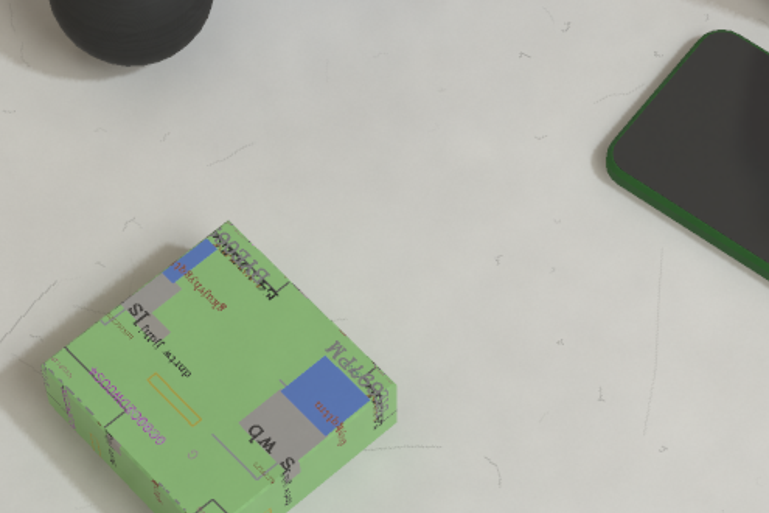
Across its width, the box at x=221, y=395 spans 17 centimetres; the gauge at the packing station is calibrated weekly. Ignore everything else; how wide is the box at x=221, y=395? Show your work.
Actual size ≈ 17.0 cm, as given
There's nothing to calculate: the width is 17.0 cm.
